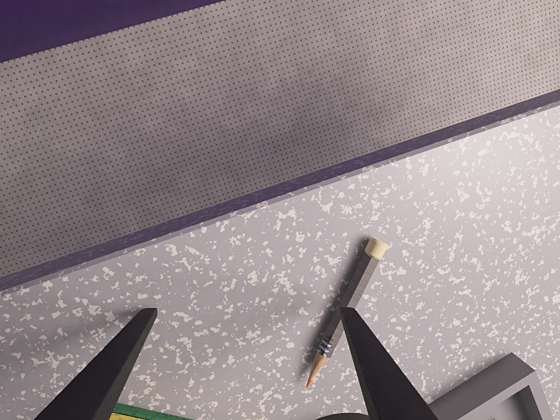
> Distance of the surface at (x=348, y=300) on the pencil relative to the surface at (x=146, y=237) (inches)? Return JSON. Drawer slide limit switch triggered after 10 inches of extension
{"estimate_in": 4}
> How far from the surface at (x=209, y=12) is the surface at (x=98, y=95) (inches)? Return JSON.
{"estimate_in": 13}
